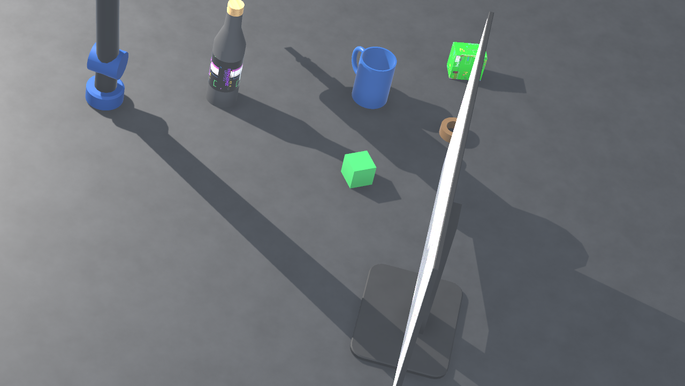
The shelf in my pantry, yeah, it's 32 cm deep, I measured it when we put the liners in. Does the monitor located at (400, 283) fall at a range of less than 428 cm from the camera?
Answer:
Yep.
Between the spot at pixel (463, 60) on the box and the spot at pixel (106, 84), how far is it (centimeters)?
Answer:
72
